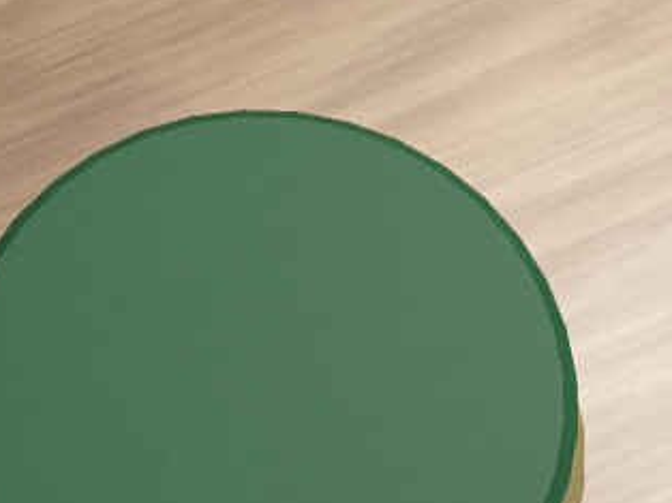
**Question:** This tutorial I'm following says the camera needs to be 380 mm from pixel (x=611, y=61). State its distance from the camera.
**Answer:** Maybe 478 mm.

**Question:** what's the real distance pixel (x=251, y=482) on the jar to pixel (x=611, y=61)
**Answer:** ~178 mm

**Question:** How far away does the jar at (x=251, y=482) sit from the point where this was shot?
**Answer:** 321 mm.

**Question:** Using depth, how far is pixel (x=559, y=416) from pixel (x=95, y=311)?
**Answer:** My estimate is 58 mm.

